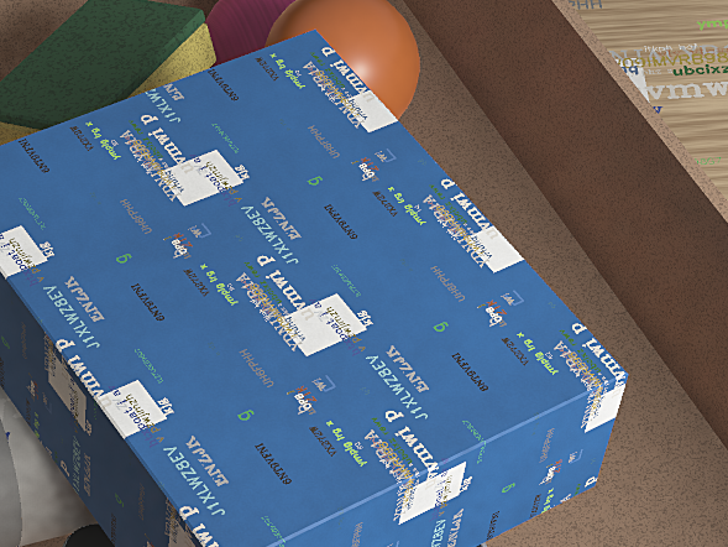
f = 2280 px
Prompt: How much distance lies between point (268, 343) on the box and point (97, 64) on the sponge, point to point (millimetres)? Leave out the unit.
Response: 242

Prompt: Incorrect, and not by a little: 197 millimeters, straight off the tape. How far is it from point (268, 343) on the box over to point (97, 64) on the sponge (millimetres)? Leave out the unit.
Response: 197

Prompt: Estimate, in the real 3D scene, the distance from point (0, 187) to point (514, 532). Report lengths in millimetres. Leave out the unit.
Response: 207

